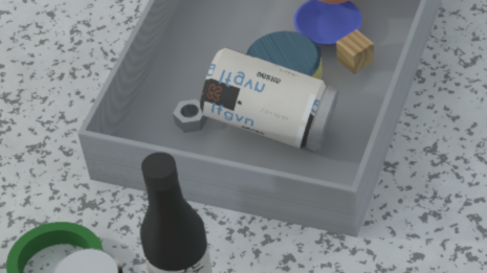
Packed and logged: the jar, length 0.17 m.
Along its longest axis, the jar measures 0.17 m.
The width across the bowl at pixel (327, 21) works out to 0.1 m.
